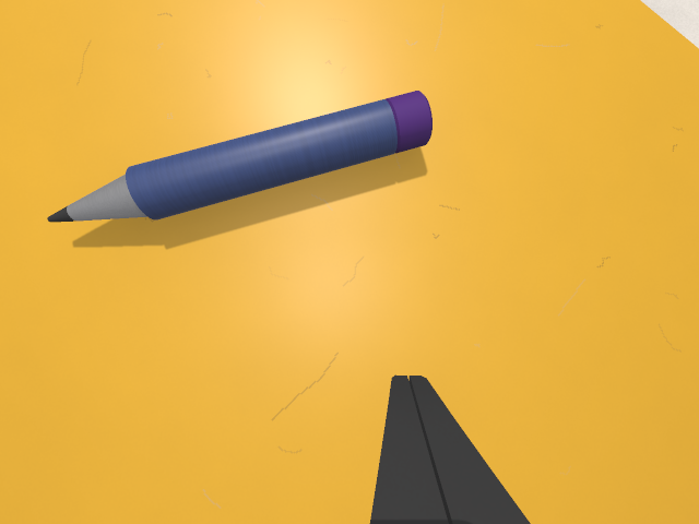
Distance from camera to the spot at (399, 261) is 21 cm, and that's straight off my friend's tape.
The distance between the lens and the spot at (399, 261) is 21 cm.
